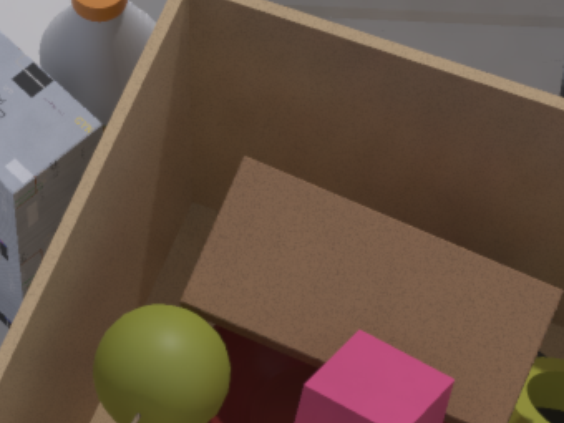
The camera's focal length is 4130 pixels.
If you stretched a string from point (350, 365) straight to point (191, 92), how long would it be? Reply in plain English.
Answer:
I'd say 0.25 m.
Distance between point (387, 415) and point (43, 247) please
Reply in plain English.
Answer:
Roughly 0.28 m.
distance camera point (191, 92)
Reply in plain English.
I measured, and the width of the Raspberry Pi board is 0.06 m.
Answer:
2.23 m or so.
